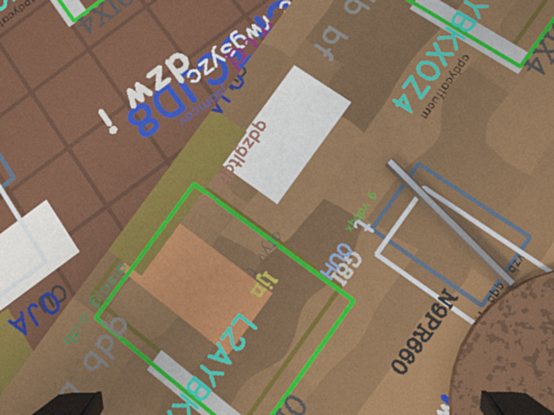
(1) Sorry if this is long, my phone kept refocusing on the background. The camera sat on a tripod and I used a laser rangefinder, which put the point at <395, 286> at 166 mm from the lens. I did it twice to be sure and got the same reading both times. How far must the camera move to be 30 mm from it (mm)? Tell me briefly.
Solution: That would be 136 mm.
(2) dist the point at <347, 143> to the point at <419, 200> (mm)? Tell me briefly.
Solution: I get 33 mm.
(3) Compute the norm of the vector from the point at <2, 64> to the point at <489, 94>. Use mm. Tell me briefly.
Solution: I get 195 mm.
